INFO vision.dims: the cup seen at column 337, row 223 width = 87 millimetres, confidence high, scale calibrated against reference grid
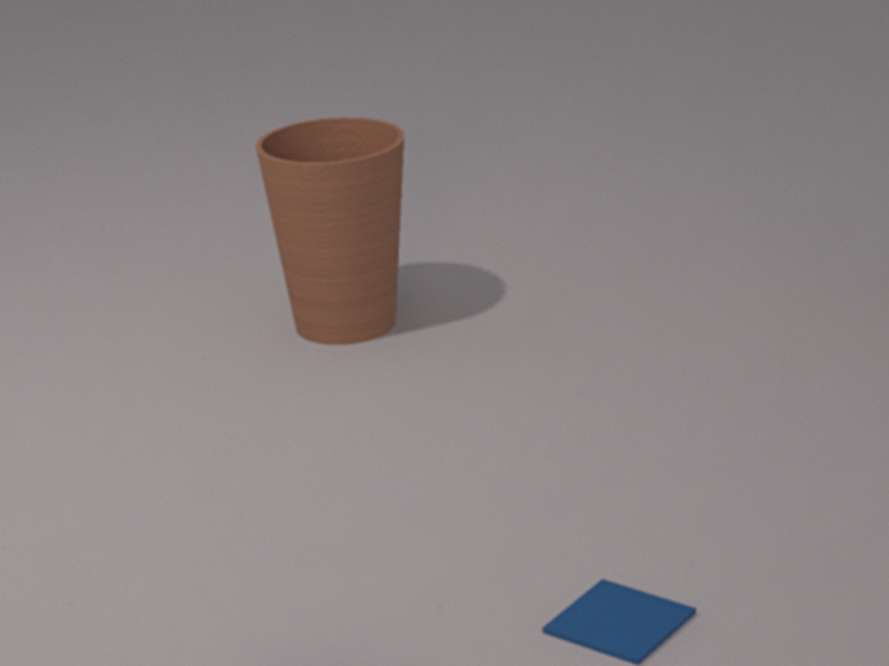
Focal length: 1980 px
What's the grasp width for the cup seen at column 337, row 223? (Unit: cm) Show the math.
Actual size ≈ 8.7 cm, as given
So the width is 8.7 cm.
